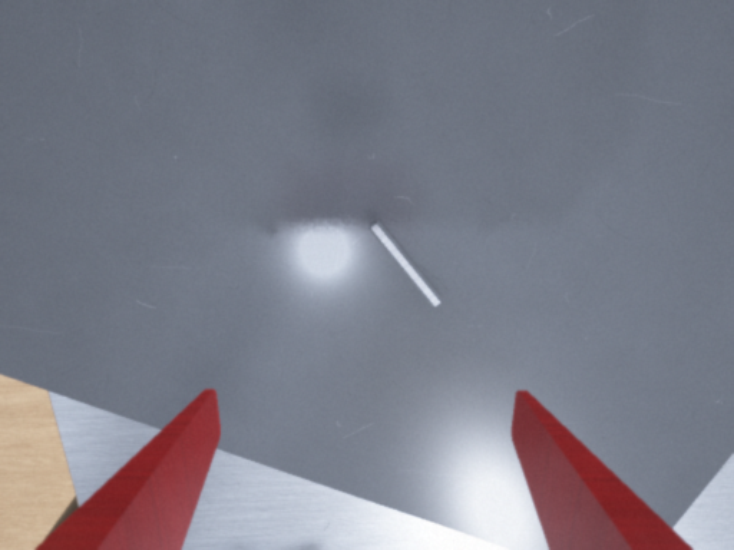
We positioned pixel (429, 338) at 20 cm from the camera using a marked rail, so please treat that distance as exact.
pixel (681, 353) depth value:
21 cm
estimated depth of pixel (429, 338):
20 cm
